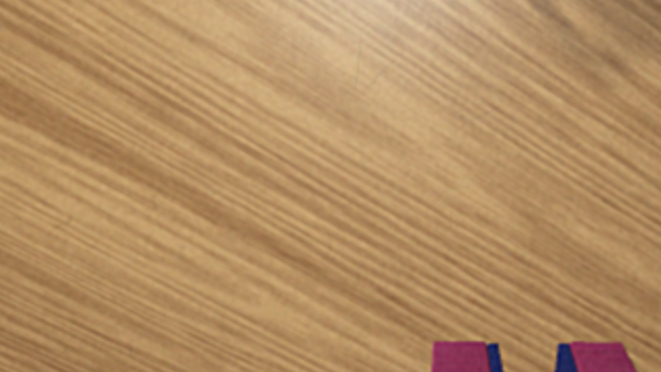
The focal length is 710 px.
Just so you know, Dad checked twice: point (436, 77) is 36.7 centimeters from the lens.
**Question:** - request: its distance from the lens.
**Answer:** 36.7 centimeters

